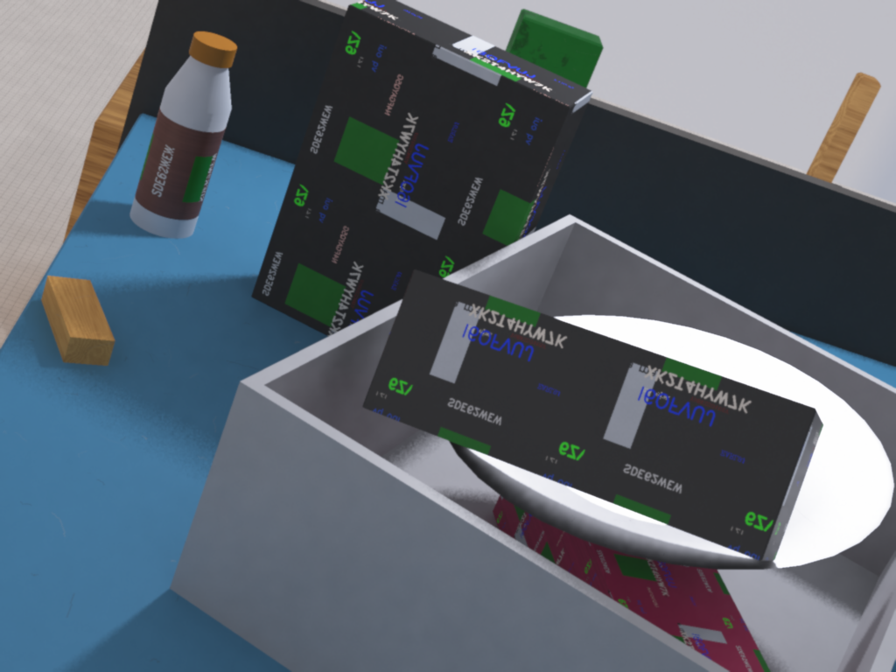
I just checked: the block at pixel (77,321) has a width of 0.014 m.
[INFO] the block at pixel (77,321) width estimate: 0.014 m
